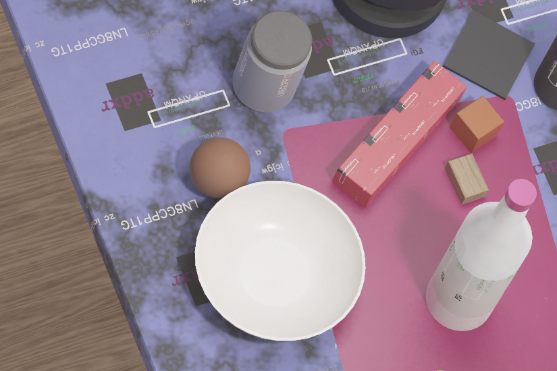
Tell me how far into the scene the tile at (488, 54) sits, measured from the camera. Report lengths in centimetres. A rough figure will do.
418 centimetres, roughly.

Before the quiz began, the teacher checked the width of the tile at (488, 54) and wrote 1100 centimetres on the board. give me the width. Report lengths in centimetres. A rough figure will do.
Roughly 8 centimetres. The 1100 centimetres figure must have the wrong number or unit.

